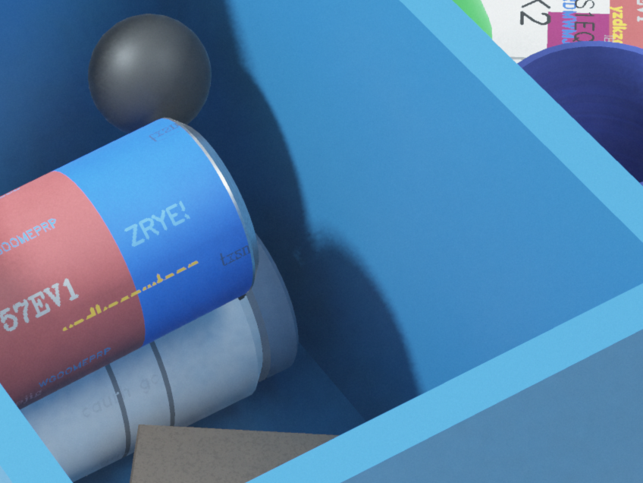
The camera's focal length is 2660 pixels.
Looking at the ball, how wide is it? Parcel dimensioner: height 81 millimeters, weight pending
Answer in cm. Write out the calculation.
Depth ~ 91.4 cm
Opposite edges: (88, 80), (209, 63)
Size in pixels = sqrt((209 - 88)**2 + (80 - 63)**2) = 122 px
Real size = depth * size in pixels / focal length = 91.4 * 122 / 2660 = 4.2 cm
